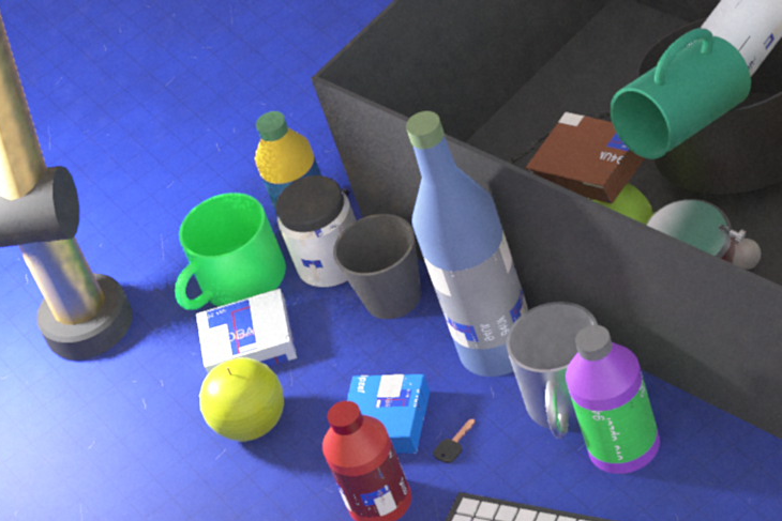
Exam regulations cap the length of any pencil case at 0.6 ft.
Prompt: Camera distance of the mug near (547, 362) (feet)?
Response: Around 8 ft

